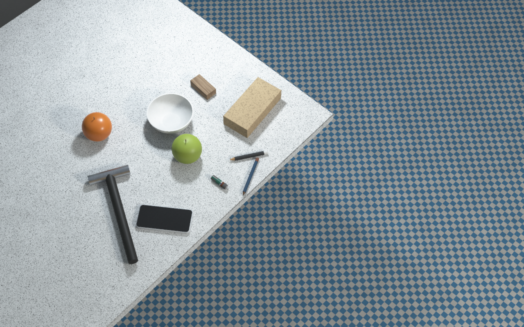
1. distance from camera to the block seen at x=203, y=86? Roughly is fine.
2.1 m
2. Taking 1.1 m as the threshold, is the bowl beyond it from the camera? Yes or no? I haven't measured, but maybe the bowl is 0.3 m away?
yes
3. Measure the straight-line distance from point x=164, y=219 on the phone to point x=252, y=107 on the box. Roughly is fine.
0.4 m
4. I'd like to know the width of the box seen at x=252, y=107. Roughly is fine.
0.1 m
